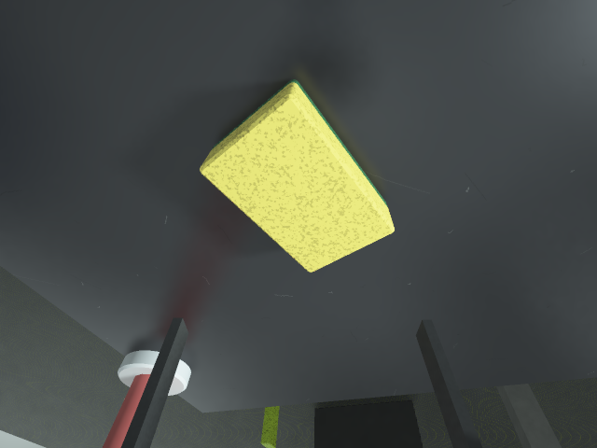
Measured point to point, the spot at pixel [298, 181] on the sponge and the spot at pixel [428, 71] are 3.7 inches apart.
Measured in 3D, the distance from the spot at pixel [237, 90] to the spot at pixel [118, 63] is 2.7 inches.
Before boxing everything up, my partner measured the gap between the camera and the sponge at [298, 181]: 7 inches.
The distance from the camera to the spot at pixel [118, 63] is 6.8 inches.
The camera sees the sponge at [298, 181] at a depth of 7 inches.
